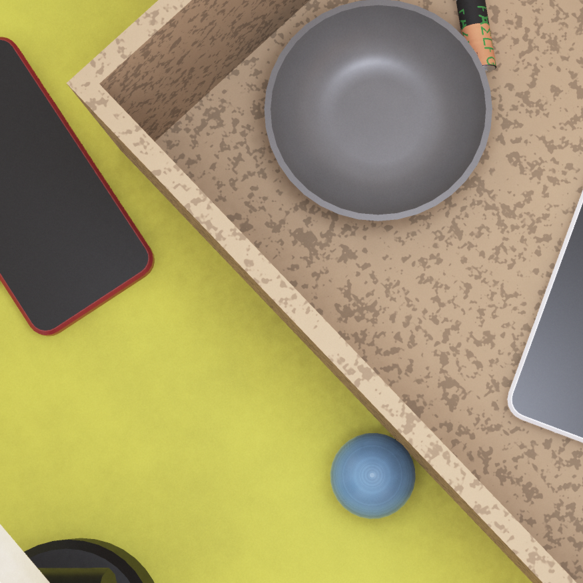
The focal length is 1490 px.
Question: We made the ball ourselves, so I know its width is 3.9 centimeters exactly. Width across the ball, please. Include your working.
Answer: Real size ~ 3.9 cm (from the question)
Answer: 3.9 cm
